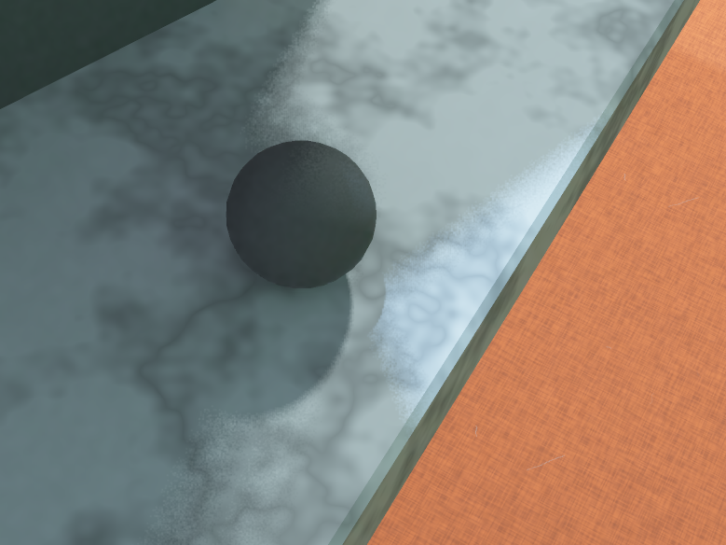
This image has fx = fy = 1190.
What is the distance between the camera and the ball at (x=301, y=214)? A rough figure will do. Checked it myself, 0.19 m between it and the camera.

0.19 m

